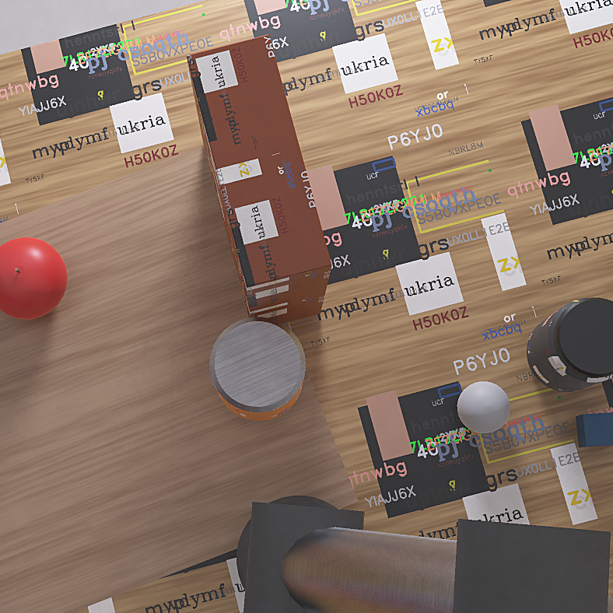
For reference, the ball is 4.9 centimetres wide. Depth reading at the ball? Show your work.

Actual size = 4.9 cm (from the question)
Endpoints: (457, 407), (509, 407)
Size in the image = 509 - 457 = 52 px
Focal length ~ 1310 px
Distance from the camera = focal length * actual size / size in the image = 1310 * 4.9 / 52 = 123.4 cm
